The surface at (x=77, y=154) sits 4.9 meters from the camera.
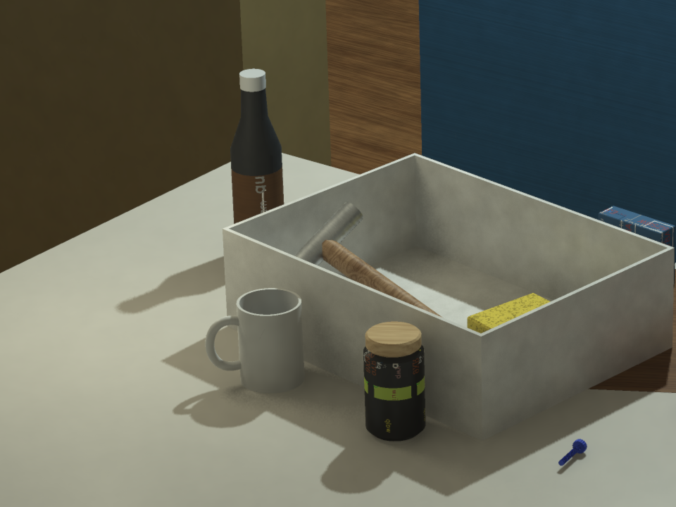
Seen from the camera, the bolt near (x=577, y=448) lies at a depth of 2.9 meters.
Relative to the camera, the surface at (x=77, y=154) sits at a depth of 4.9 meters.
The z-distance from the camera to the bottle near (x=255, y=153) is 3.3 meters.
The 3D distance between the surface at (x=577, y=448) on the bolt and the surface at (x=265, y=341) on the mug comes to 0.4 meters.
